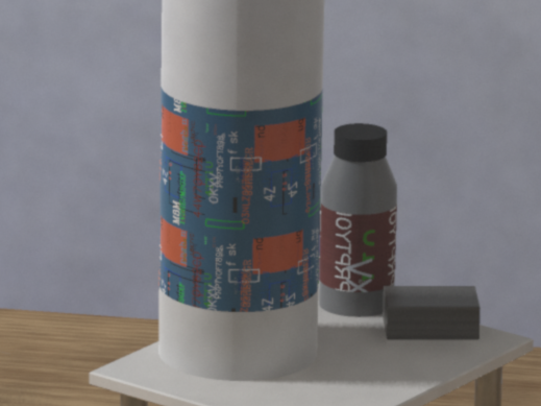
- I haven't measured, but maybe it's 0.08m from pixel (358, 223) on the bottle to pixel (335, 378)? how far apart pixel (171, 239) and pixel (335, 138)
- 0.14m
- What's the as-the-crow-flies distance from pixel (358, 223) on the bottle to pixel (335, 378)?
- 0.11m
